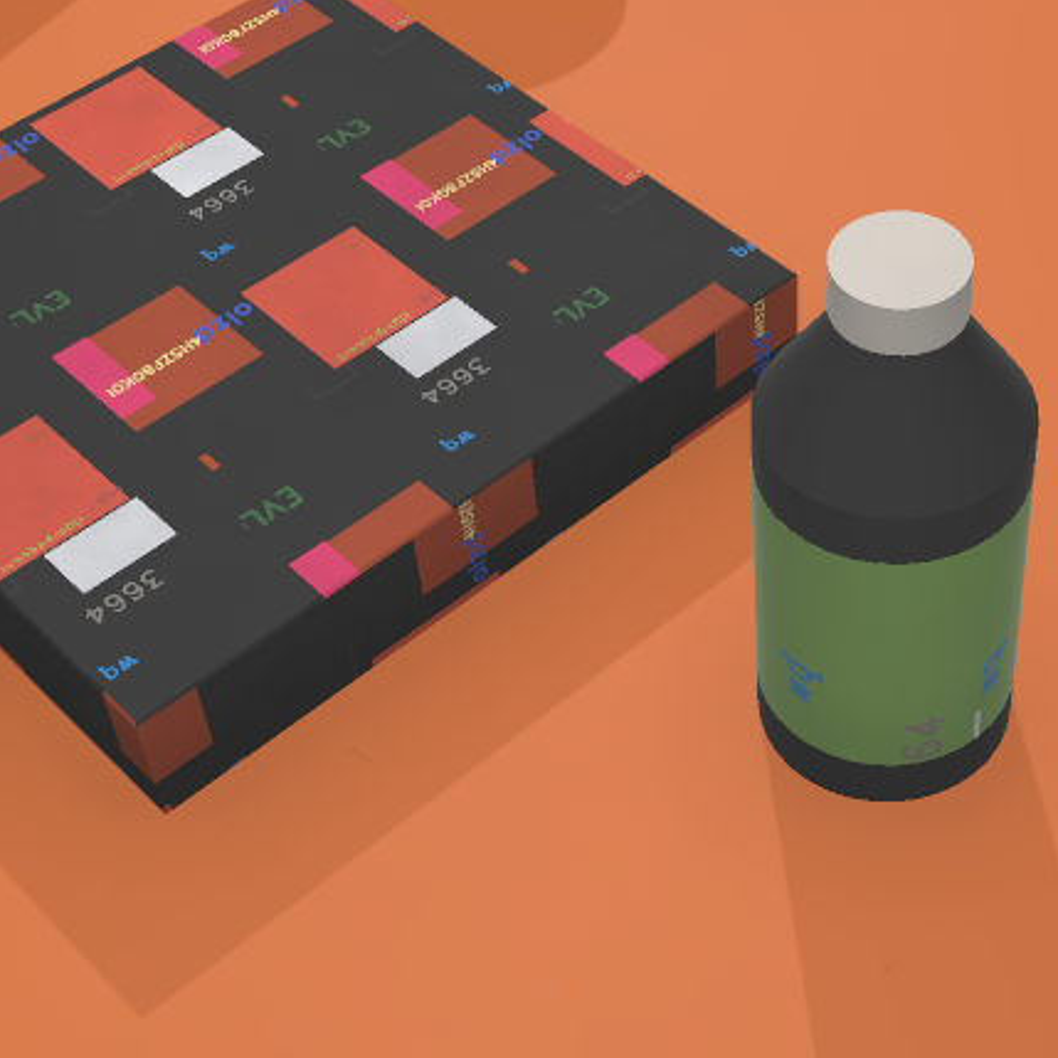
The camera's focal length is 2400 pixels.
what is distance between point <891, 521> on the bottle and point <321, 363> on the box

19.5 centimeters

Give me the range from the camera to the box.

62.9 centimeters

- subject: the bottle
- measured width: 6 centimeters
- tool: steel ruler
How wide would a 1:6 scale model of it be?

1 centimeter

